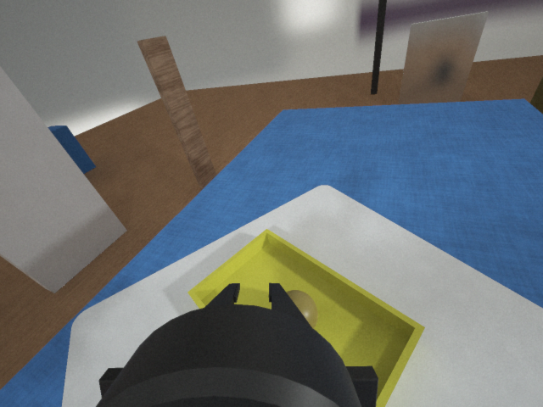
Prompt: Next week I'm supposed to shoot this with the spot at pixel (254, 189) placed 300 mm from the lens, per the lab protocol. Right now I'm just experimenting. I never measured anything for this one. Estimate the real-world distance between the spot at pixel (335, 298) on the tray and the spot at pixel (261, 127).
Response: Approximately 2596 mm

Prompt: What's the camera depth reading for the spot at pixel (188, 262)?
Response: Approximately 312 mm

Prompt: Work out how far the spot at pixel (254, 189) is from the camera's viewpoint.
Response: Approximately 426 mm

